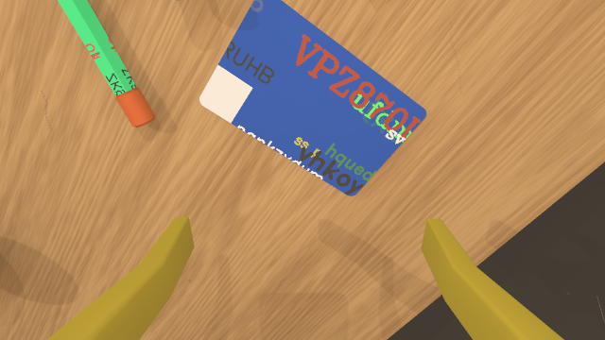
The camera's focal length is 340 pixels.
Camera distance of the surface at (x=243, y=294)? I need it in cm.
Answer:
20.2
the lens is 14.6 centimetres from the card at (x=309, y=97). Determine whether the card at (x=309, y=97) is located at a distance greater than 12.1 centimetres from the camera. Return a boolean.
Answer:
True
